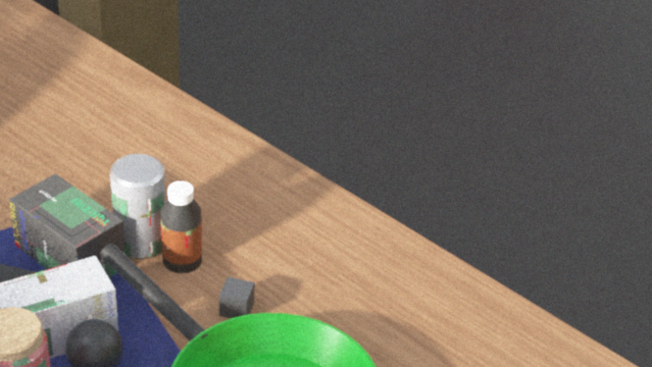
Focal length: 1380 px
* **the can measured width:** 6cm
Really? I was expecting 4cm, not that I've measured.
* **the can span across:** 6cm
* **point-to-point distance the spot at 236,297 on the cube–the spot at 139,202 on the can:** 17cm
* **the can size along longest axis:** 13cm
